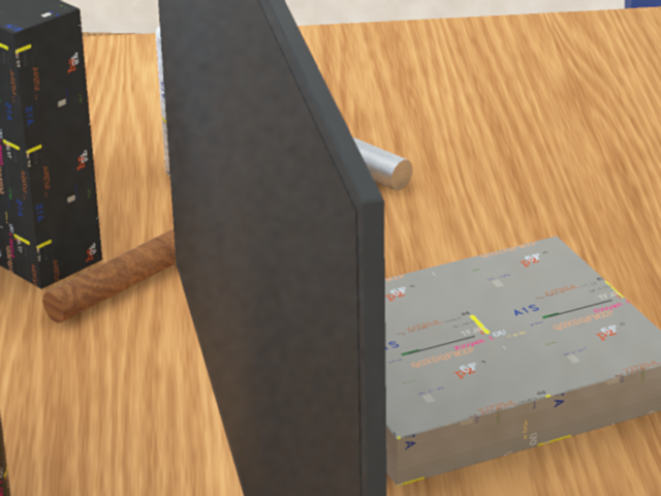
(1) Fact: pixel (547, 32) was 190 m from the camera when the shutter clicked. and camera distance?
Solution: That 190 m doesn't fit this picture. I'd estimate 193.5 cm.
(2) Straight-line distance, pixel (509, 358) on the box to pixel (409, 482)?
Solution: Approx. 11.9 cm.
